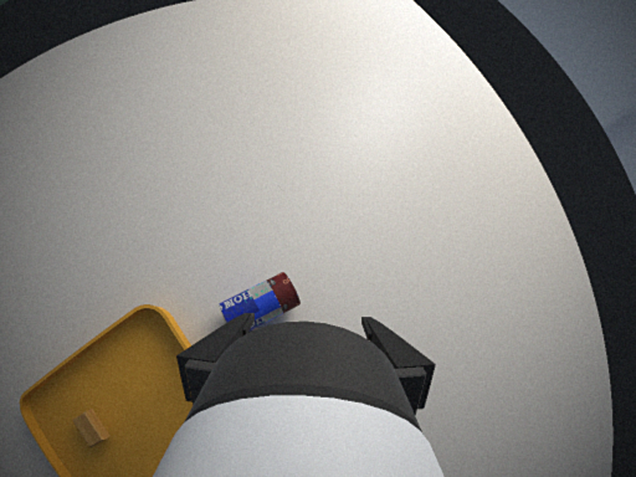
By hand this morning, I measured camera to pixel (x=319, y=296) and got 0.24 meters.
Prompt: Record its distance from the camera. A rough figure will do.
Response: 0.24 meters.

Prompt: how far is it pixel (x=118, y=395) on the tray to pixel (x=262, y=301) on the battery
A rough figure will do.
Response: Approximately 0.15 meters.

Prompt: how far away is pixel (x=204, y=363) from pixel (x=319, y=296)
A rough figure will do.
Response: Approximately 0.14 meters.

